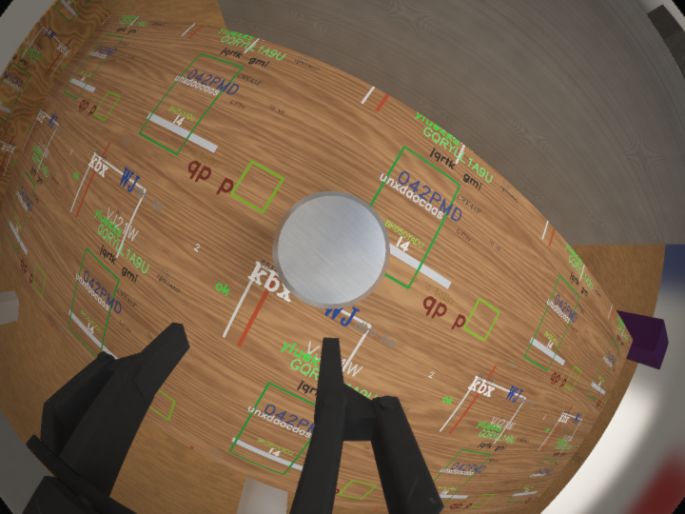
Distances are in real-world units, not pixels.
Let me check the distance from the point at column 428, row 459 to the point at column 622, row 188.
About 75.4 cm.
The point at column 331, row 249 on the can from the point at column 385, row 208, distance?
roughly 13.5 cm
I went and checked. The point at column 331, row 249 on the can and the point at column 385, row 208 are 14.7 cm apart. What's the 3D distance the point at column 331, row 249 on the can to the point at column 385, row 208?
That's given as 14.7 cm.
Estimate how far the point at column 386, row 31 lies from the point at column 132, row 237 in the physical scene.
Straight line: 69.6 cm.
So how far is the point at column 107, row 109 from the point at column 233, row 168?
It comes to 28.4 cm.
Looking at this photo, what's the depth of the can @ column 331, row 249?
Depth: 17 cm.
